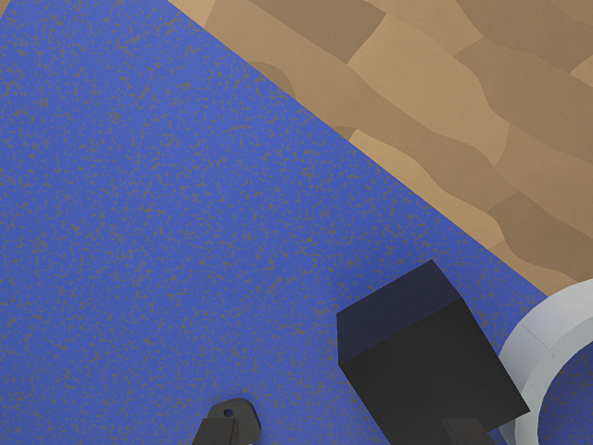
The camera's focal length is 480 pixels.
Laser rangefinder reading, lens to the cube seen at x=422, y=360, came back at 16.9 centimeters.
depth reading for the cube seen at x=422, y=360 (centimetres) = 16.9
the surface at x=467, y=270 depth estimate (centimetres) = 21.2
